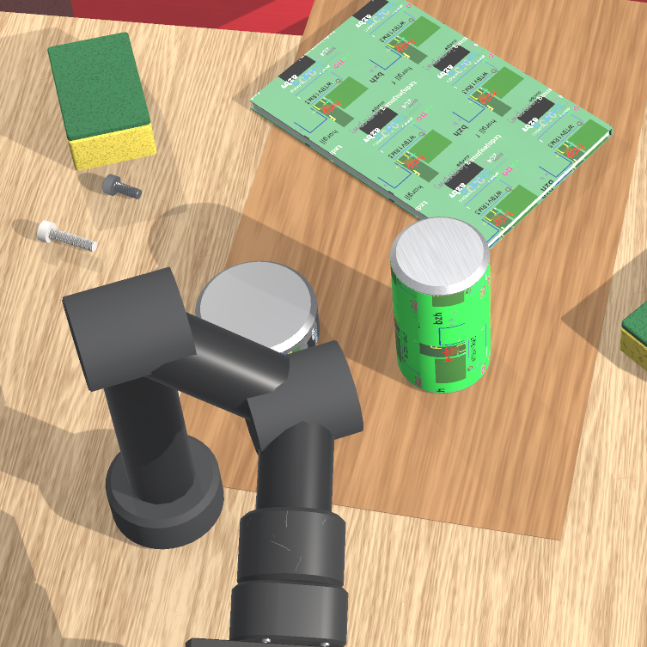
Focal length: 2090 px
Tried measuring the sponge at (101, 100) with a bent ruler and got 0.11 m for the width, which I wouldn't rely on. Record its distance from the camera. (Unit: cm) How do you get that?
Physical size ≈ 6.1 cm
Endpoints: (61, 109), (142, 91)
Apparent size = sqrt((142 - 61)^2 + (109 - 91)^2) = 83 px
Depth = focal length * physical size / apparent size = 2090 * 6.1 / 83 = 153.6 cm
